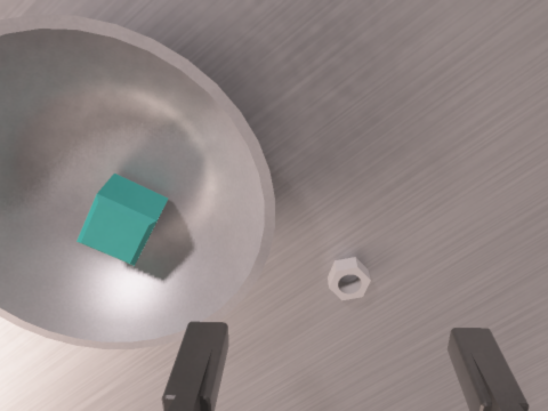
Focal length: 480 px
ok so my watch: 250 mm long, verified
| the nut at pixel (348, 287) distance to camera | 170 mm |
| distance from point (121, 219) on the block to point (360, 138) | 75 mm |
